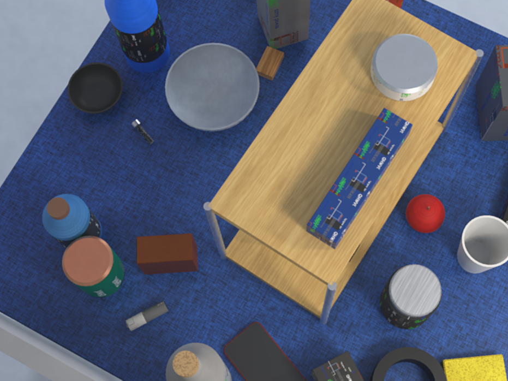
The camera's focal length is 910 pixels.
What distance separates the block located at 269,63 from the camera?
1.5 metres from the camera.
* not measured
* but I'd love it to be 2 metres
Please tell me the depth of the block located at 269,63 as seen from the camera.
Maybe 1.5 metres.
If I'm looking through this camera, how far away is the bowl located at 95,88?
That's 1.5 metres.
